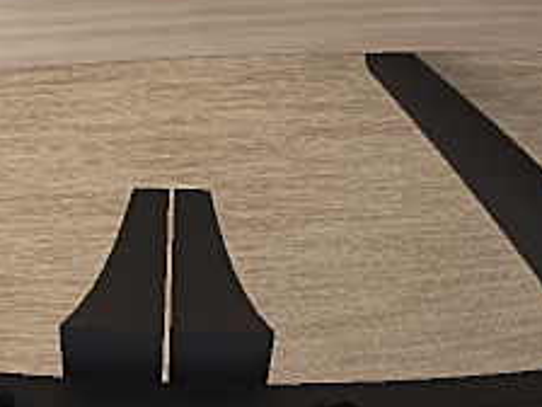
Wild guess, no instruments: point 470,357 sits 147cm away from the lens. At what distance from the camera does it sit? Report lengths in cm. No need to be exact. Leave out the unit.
174
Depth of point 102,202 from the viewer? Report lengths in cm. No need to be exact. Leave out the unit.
138
